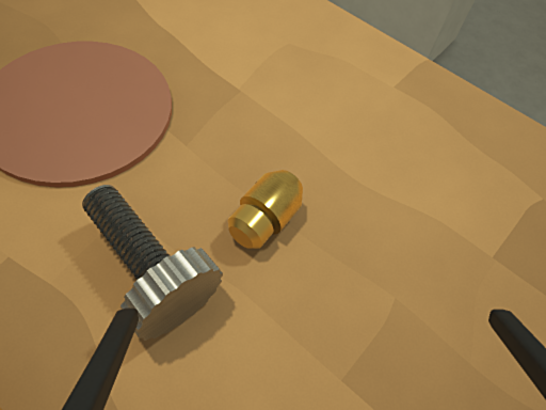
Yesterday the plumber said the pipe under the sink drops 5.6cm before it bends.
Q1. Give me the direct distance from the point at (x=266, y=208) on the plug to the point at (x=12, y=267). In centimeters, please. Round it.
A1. ~11cm.

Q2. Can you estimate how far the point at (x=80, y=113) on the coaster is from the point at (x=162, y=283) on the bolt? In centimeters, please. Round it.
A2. ~12cm.

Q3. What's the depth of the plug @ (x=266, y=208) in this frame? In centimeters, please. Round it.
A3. ~20cm.

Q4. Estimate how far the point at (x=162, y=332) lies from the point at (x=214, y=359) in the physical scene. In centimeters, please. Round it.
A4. ~2cm.

